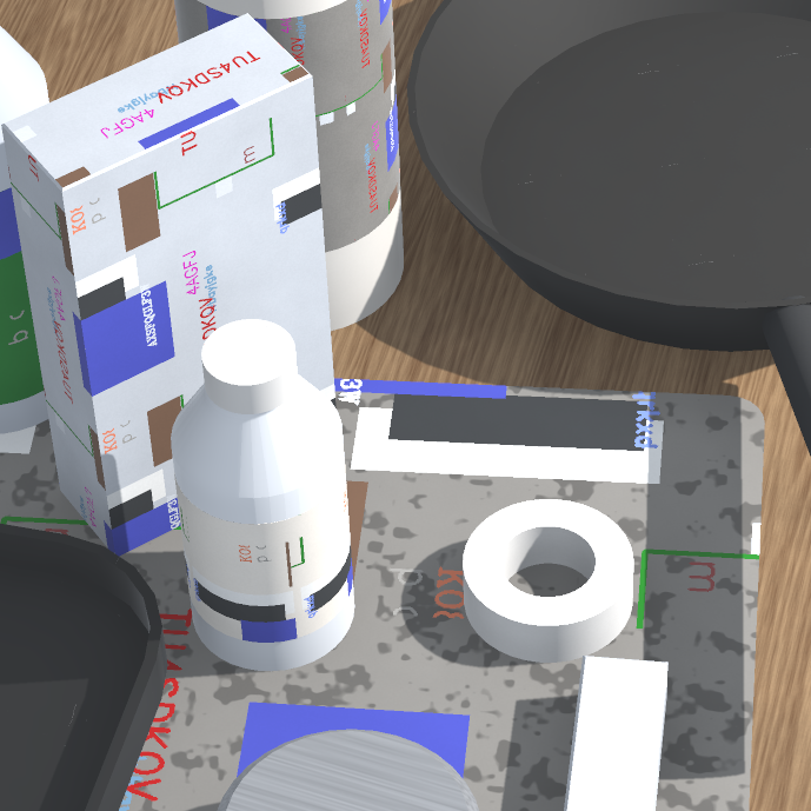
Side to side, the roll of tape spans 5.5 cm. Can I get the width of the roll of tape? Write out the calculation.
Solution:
Actual size ≈ 5.5 cm (as stated)
So the width is 5.5 cm.
